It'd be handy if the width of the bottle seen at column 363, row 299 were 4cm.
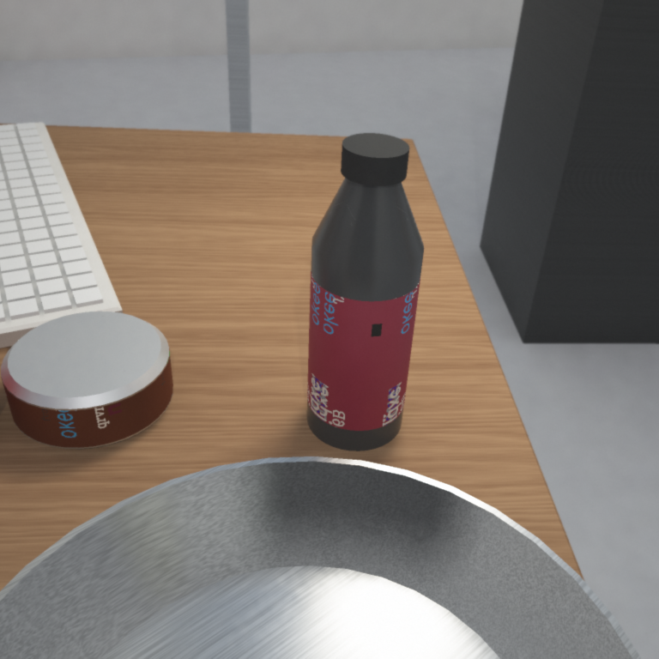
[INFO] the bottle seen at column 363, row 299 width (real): 5.2cm.
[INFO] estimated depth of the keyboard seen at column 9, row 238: 51.6cm.
